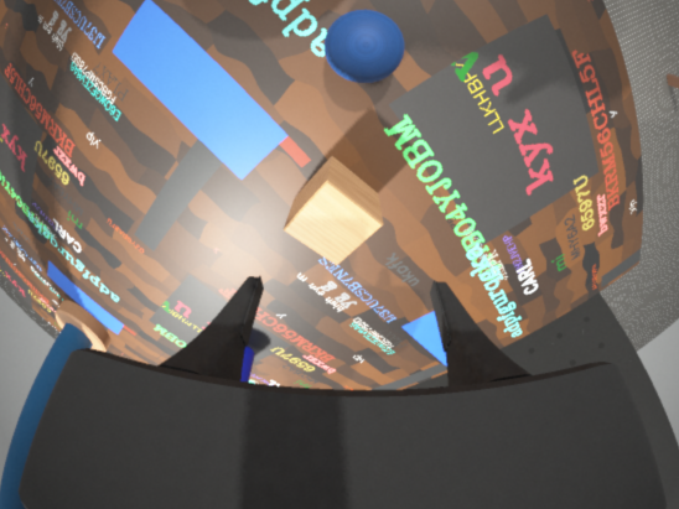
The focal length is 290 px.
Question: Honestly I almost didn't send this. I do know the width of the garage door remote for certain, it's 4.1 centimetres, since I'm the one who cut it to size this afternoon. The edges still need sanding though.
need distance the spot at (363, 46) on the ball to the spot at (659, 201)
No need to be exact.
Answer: ~226 centimetres

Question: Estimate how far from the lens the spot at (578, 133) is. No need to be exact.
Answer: ~12 centimetres

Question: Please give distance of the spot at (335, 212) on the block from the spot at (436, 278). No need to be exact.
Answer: ~11 centimetres

